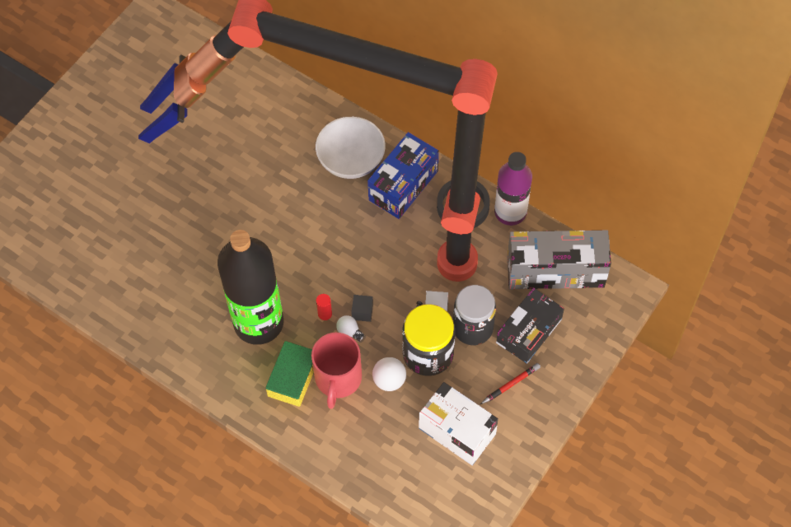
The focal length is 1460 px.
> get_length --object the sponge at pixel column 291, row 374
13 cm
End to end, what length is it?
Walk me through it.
Actual size ≈ 13.0 cm (your figure)
There's nothing to calculate: the length is 13.0 cm.
